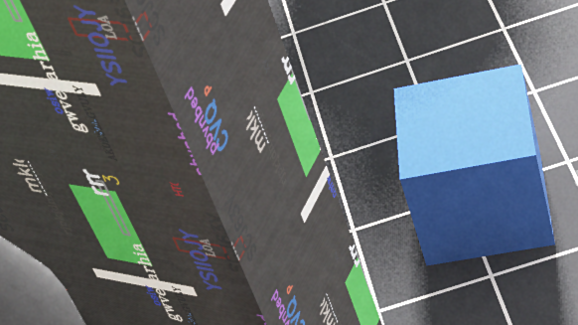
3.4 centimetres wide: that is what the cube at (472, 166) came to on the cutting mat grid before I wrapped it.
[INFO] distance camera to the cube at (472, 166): 35.8 centimetres
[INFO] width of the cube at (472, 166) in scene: 3.4 centimetres
